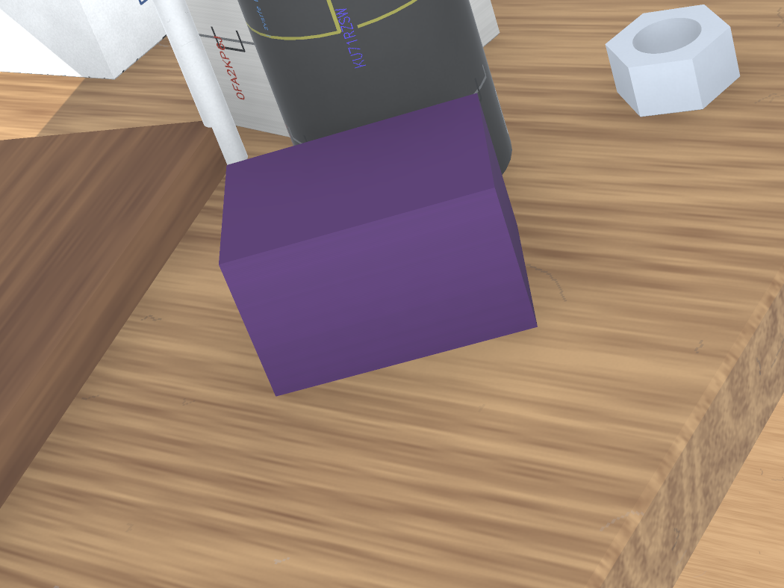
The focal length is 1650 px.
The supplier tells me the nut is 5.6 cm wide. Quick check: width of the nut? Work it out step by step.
Real size = 5.6 cm (as stated)
So the width is 5.6 cm.
